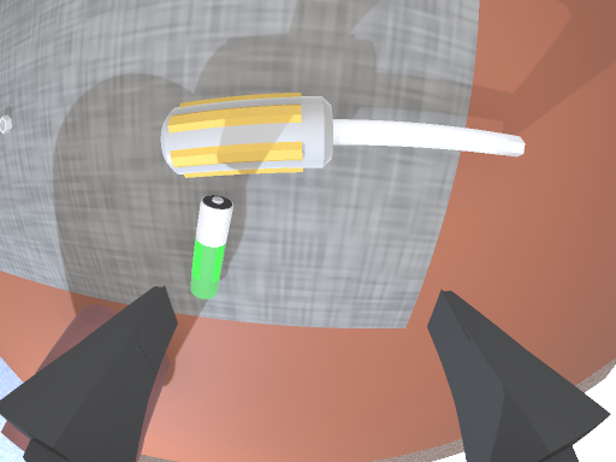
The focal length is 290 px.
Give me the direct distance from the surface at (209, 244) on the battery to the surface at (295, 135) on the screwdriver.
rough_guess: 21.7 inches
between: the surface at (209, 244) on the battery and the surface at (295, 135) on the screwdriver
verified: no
Looks like 2.4 inches.
